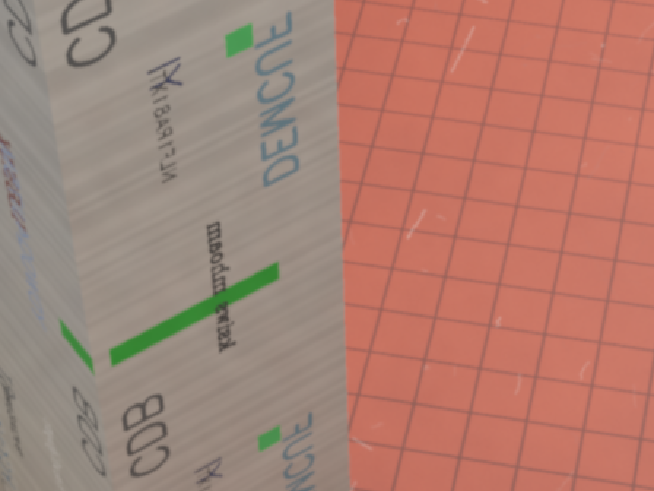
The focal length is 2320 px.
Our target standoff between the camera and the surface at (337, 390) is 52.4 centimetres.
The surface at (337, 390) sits 47.4 centimetres from the camera.
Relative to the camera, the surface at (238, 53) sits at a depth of 39 centimetres.
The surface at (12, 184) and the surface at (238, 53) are 5.1 centimetres apart.
